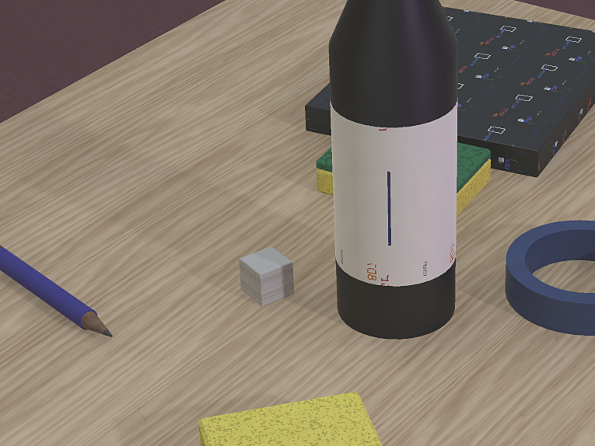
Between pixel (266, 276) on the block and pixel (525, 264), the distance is 16.6 centimetres.
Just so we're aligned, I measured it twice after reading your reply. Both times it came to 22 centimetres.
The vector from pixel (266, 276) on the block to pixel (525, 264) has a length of 22 centimetres.
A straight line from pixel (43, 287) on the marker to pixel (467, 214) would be 40 centimetres long.
